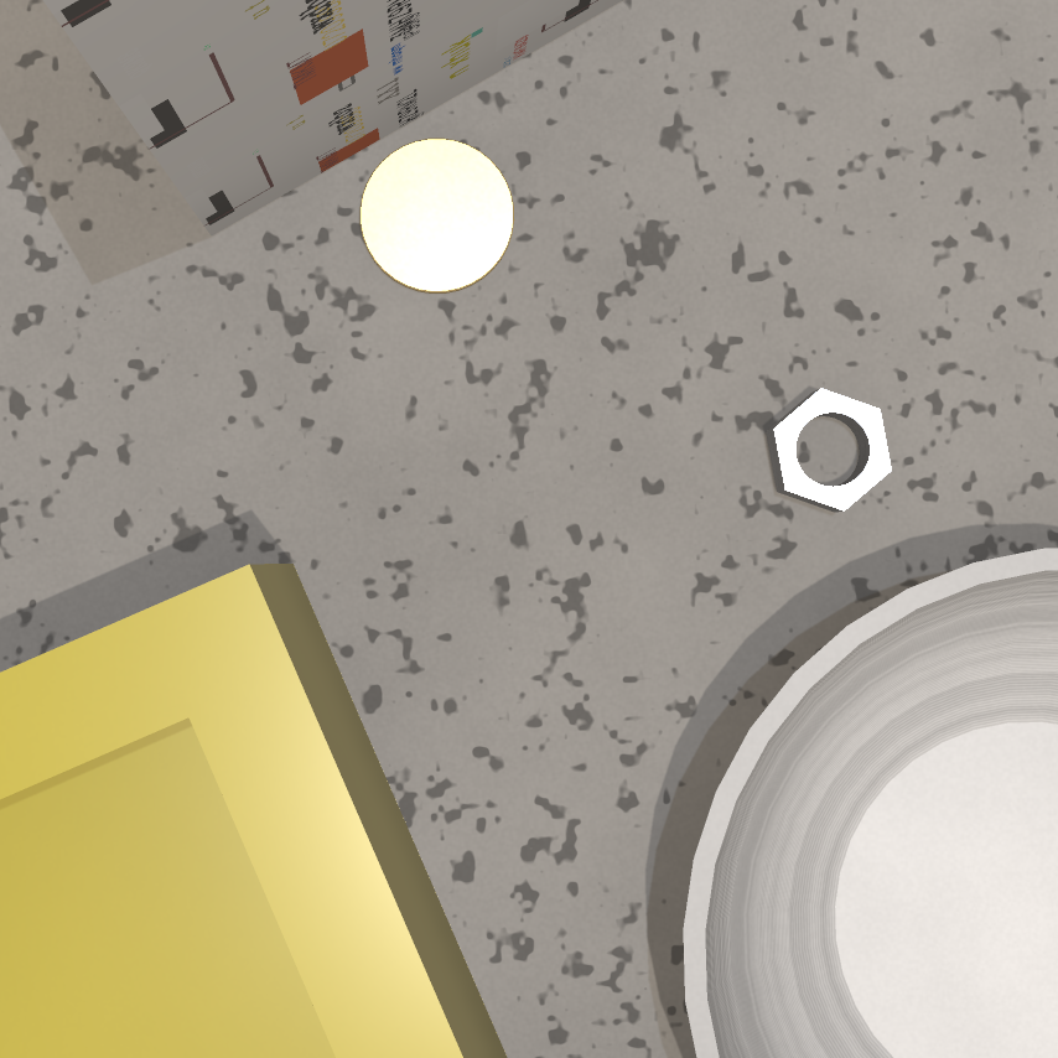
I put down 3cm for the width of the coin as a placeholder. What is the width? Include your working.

Distance from the camera ~ 33.3 cm
Edge pixels: (359, 215), (513, 215)
Size in pixels = 513 - 359 = 154 px
Focal length ~ 2210 px
Actual size = distance from the camera * size in pixels / focal length = 33.3 * 154 / 2210 = 2.3 cm
